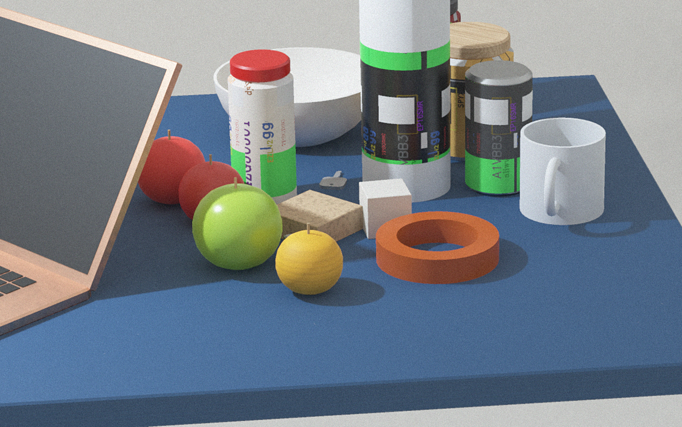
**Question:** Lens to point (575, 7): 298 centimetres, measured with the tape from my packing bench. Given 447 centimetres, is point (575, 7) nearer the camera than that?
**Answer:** yes

